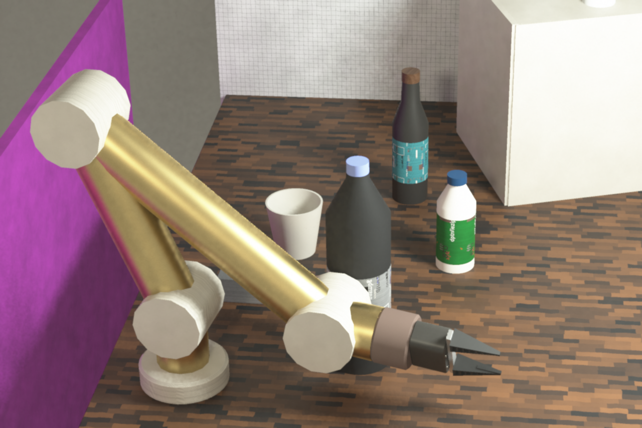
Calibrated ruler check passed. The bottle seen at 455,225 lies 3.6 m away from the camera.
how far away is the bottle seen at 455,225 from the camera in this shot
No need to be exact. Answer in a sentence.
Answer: That's 3.6 m.
